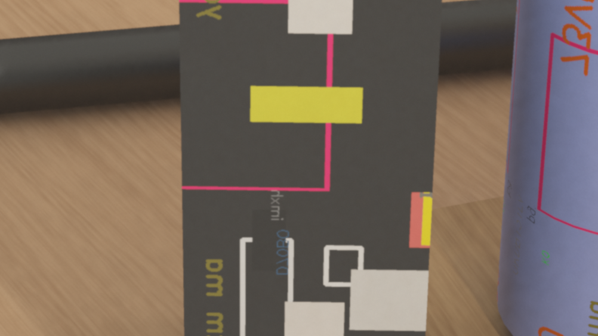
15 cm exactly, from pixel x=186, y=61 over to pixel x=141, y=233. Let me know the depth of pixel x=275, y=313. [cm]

46 cm.

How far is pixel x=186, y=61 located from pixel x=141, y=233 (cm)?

15 cm.

